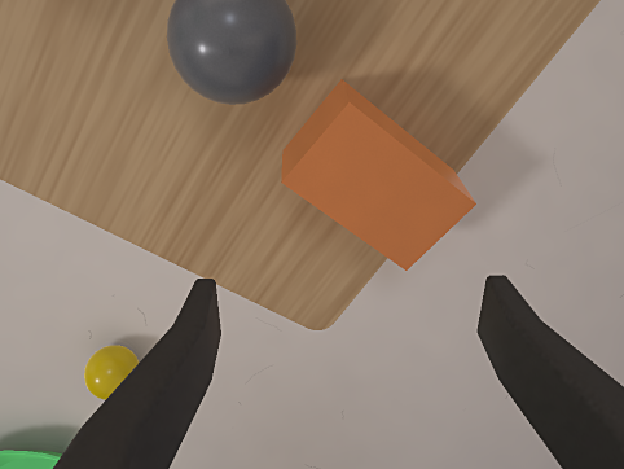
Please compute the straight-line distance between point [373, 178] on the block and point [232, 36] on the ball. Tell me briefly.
Roughly 9.1 cm in a straight line.
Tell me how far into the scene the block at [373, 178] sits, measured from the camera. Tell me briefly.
25 cm, roughly.
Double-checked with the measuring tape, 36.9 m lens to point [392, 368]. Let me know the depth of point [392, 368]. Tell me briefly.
36.9 m can't be right. It looks like about 36.9 cm.
